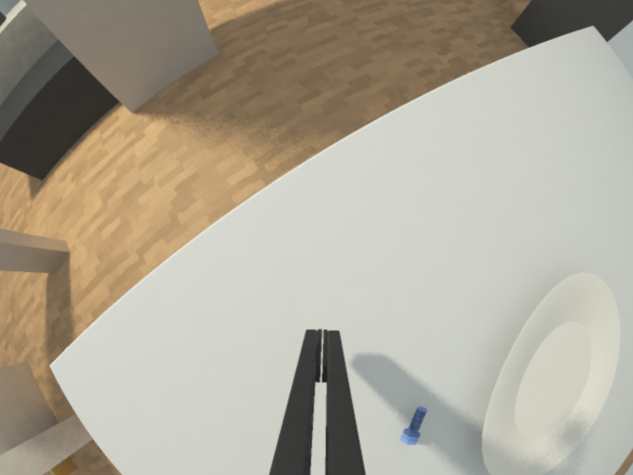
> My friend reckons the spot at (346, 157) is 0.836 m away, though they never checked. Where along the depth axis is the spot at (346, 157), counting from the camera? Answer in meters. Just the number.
0.18
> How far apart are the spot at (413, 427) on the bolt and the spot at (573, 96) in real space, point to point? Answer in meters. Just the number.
0.401
